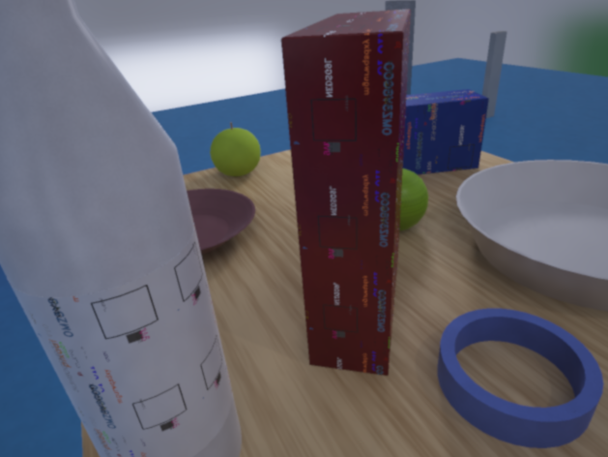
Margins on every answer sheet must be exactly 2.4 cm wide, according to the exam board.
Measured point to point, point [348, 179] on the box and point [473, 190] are 28.6 cm apart.
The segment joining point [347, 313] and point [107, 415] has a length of 14.8 cm.
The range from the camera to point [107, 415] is 18.4 cm.
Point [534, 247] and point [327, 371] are 25.1 cm apart.
